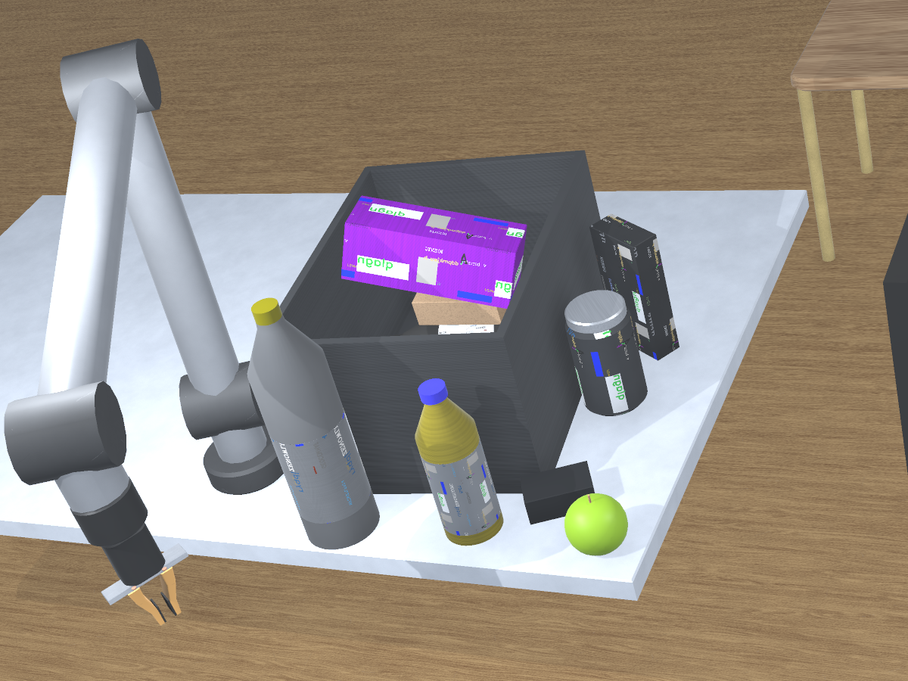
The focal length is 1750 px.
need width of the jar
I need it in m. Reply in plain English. 0.08 meters or so.
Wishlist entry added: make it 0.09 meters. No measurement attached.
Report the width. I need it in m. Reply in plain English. 0.08 meters
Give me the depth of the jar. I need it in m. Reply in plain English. It's about 2.03 meters away.
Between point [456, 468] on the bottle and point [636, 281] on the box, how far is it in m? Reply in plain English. Roughly 0.37 meters in a straight line.
